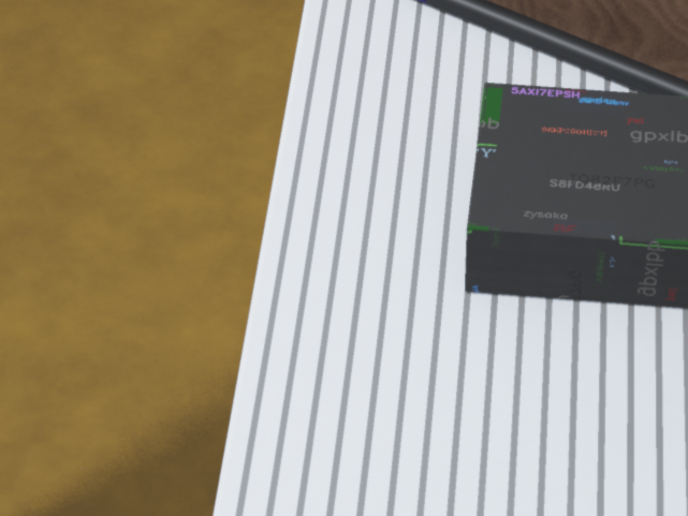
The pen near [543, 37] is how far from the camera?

82.6 centimeters or so.

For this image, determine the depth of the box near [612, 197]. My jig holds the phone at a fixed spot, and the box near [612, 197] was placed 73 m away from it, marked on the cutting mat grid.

I think there's been a mix-up: it looks like 73.3 centimeters, not 73 m.

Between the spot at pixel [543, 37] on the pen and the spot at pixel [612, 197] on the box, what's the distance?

Straight line: 11.1 centimeters.

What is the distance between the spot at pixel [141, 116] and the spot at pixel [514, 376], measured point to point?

It comes to 127.8 centimeters.

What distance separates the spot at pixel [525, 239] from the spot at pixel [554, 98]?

About 6.6 centimeters, straight-line.

